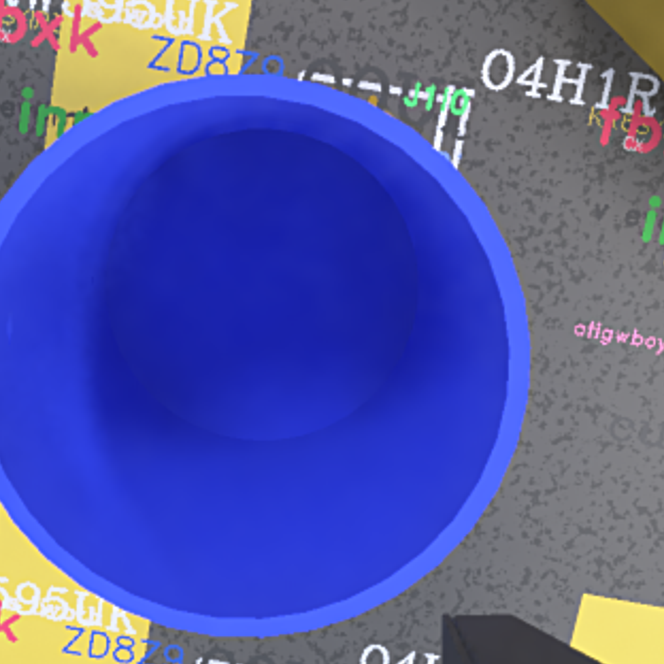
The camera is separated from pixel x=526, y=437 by 244 millimeters.
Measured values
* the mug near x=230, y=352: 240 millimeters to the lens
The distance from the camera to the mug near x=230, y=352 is 240 millimeters.
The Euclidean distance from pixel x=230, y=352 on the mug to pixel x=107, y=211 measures 52 millimeters.
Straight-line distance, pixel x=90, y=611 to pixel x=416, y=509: 134 millimeters.
